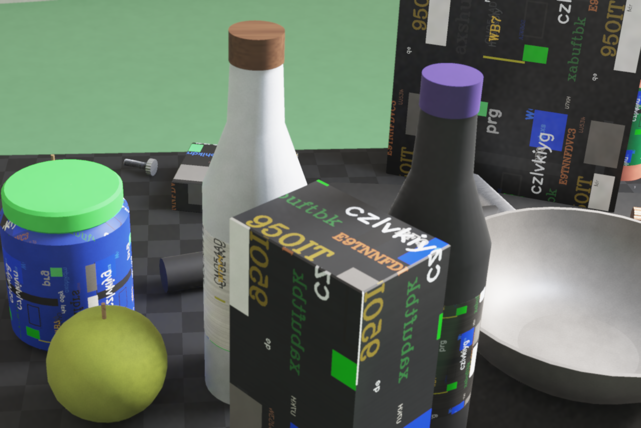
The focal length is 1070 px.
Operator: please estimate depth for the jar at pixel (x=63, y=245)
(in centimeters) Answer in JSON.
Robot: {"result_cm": 64.8}
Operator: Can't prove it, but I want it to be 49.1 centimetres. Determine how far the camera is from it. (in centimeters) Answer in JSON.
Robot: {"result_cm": 64.8}
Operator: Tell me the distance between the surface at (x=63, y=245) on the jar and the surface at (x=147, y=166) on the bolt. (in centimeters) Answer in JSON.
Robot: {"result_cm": 26.4}
